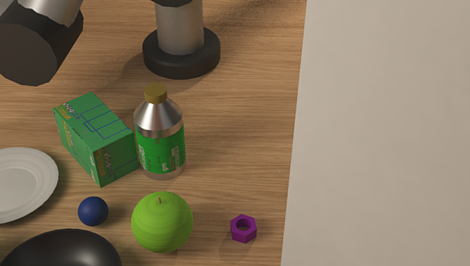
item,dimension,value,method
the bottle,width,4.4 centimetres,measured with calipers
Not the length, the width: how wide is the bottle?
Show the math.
Physical size ≈ 4.4 cm (your figure)
So the width is 4.4 cm.
